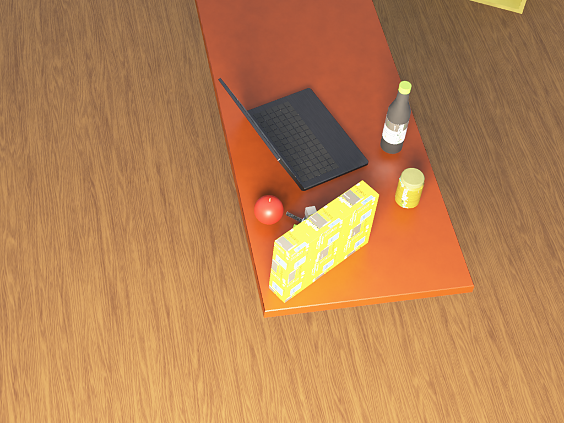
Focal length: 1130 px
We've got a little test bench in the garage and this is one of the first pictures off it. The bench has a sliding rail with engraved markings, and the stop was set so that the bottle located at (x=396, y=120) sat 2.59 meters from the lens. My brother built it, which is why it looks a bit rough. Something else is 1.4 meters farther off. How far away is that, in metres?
It works out to 3.99 meters.
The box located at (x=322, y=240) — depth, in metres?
2.32 meters.
